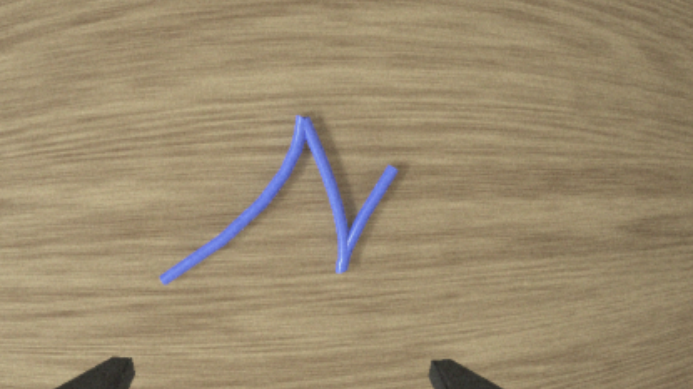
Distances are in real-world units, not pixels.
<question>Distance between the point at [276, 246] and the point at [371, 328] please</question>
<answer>About 7.1 cm</answer>
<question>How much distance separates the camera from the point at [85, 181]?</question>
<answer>About 19.5 cm</answer>
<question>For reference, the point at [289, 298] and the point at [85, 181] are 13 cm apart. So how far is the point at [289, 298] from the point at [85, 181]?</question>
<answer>13 cm</answer>
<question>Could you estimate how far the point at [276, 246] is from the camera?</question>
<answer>About 23.7 cm</answer>
